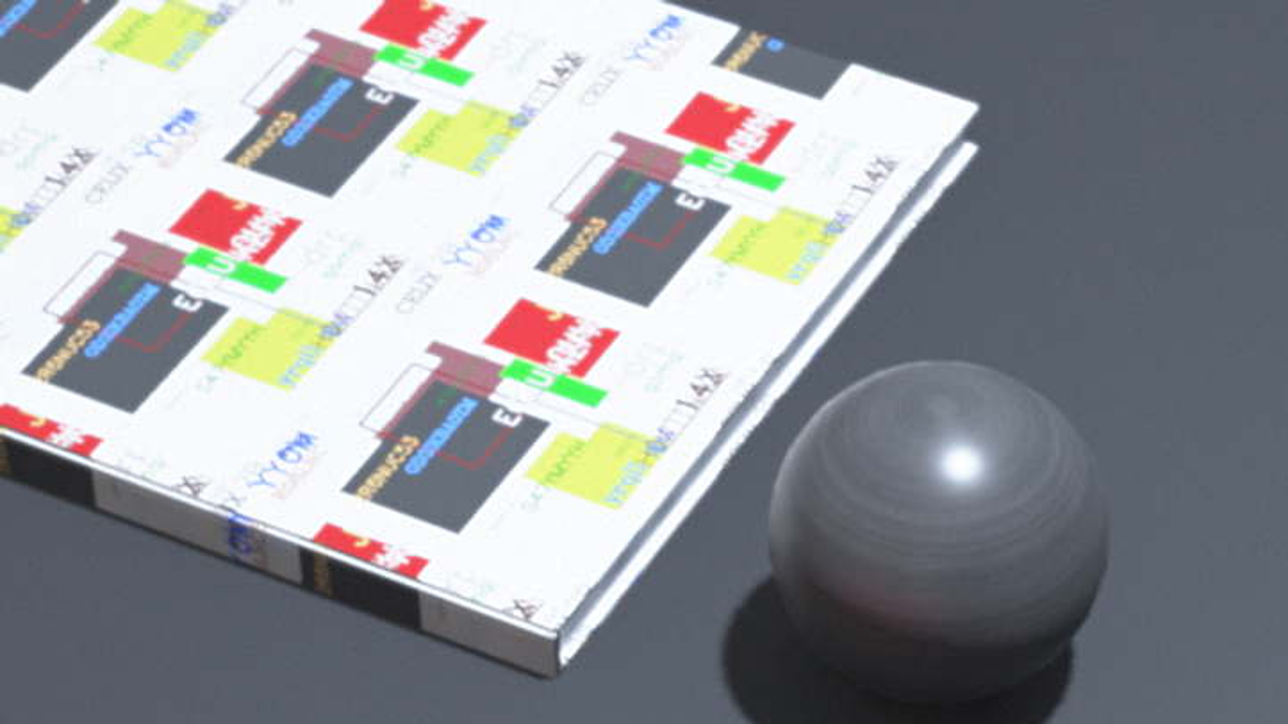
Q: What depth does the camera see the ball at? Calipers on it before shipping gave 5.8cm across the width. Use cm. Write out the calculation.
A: Real span: about 5.8 cm (as stated)
Edge pixels: (769, 533), (1108, 533)
Span in pixels = 1108 - 769 = 339 px
Focal length: about 5540 px
Depth = focal length * real span / span in pixels = 5540 * 5.8 / 339 = 94.8 cm
